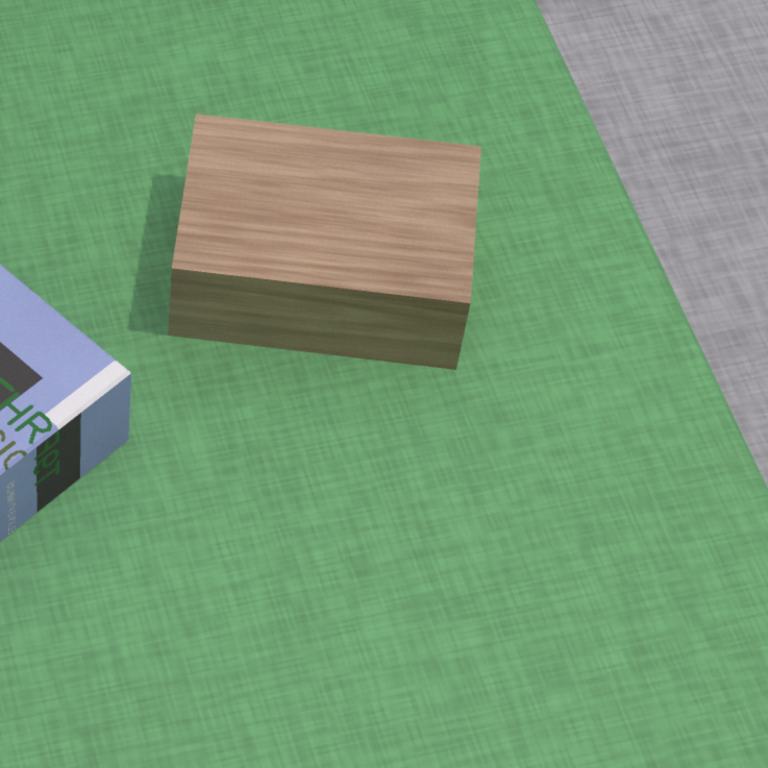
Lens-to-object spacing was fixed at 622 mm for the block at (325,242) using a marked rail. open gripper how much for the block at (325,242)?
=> 72 mm
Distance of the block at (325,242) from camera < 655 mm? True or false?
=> true
